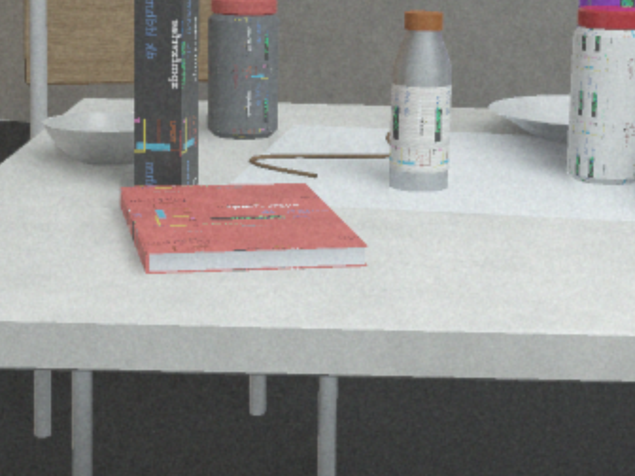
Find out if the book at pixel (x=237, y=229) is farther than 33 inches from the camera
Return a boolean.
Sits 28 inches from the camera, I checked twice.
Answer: False
